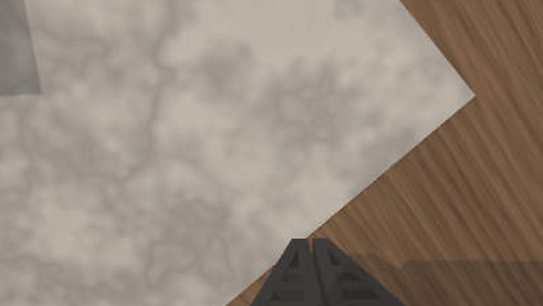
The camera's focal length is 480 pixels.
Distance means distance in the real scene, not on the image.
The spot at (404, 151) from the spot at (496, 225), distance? approx 4.9 cm
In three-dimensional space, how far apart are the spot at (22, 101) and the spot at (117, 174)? Just about 4.1 cm.
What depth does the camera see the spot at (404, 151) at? The depth is 17.5 cm.
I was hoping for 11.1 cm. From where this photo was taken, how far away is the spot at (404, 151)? Estimated at 17.5 cm.
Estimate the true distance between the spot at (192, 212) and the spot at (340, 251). Around 7.7 cm, point to point.
